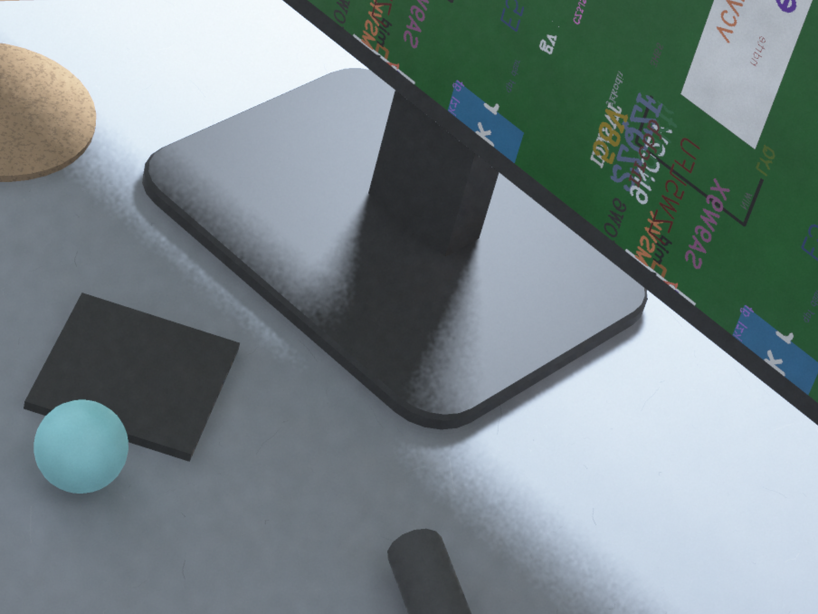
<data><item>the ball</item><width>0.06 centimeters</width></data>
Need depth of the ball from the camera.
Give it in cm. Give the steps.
0.06 centimeters can't be right, so I'll go by the picture.
Real size ≈ 3.9 cm
Endpoints: (47, 479), (114, 413)
Apparent size = √((114 − 47)² + (479 − 413)²) = 94 px
Focal length ≈ 2530 px
Distance = focal length × real size ÷ apparent size = 2530 × 3.9 ÷ 94 = 105.0 cm
